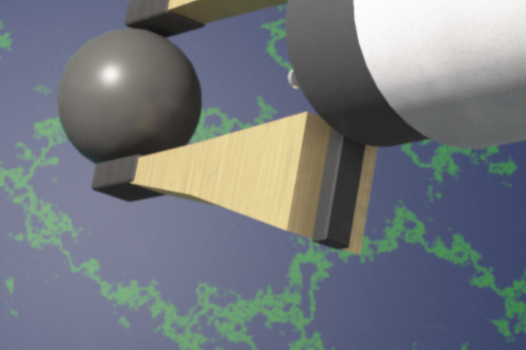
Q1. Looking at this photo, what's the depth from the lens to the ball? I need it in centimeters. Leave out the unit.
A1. 68.8

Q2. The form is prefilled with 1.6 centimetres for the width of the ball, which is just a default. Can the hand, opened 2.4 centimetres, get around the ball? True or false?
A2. False

